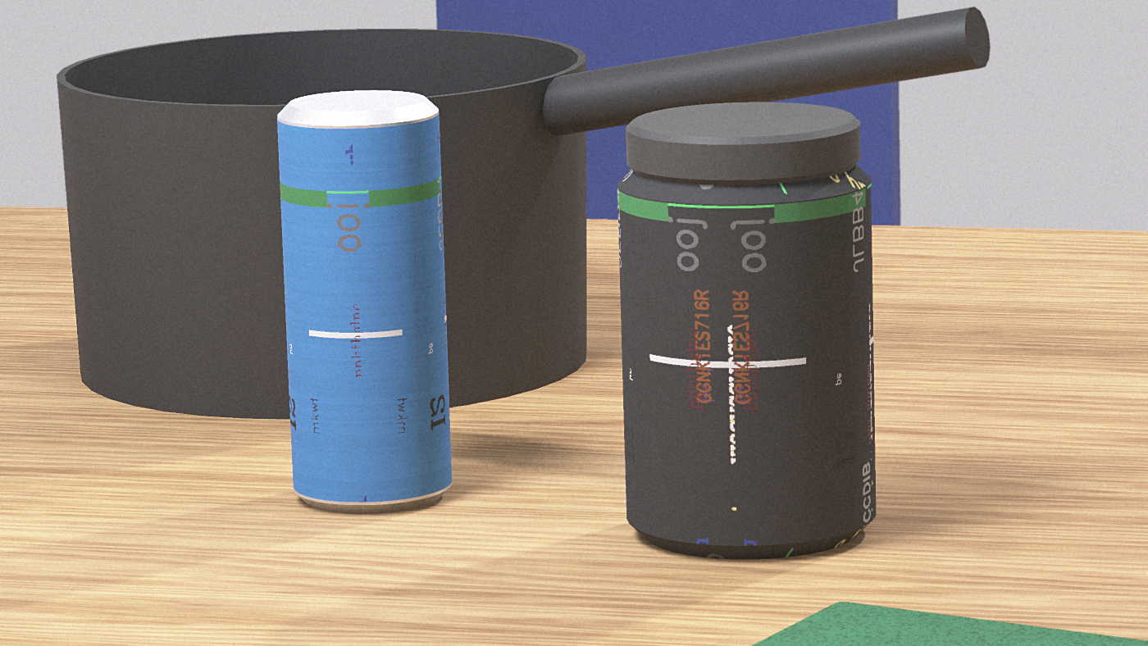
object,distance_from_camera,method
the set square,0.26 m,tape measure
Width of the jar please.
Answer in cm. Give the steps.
Distance ≈ 136.0 cm
Opposite edges: (622, 332), (873, 329)
Size in the image = sqrt((873 - 622)^2 + (332 - 329)^2) = 251 px
Focal length ≈ 4330 px
Real size = distance * size in the image / focal length = 136.0 * 251 / 4330 = 7.9 cm
